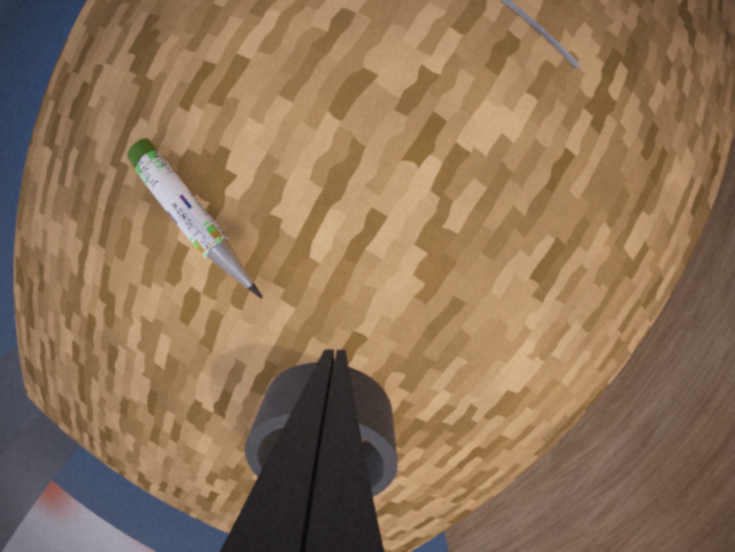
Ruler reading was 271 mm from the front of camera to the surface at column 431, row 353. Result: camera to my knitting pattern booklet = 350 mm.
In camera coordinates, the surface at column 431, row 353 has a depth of 271 mm.
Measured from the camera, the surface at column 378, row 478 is 239 mm away.
